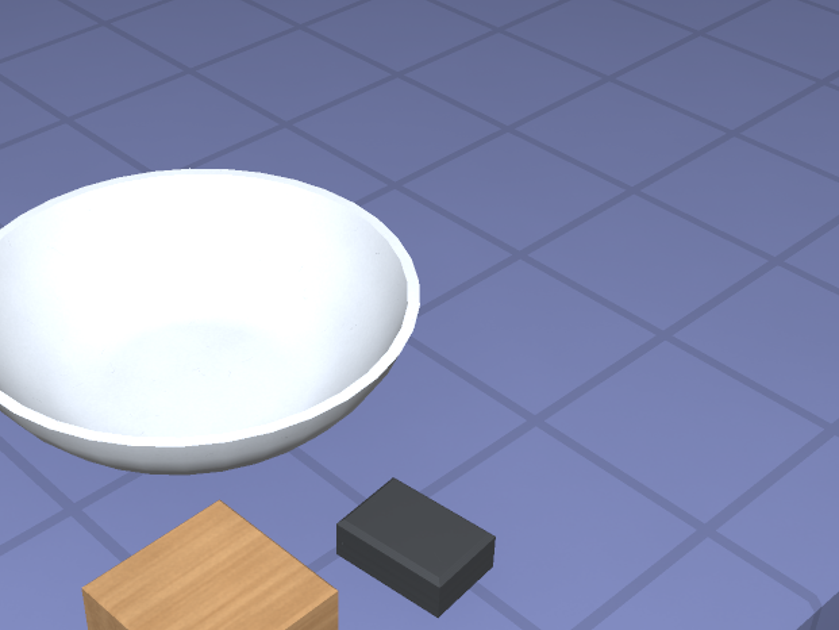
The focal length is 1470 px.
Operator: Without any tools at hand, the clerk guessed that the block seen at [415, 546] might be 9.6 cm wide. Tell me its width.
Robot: The width across the block seen at [415, 546] works out to 2.2 cm.
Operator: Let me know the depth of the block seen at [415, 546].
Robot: The camera sees the block seen at [415, 546] at a depth of 32.5 cm.
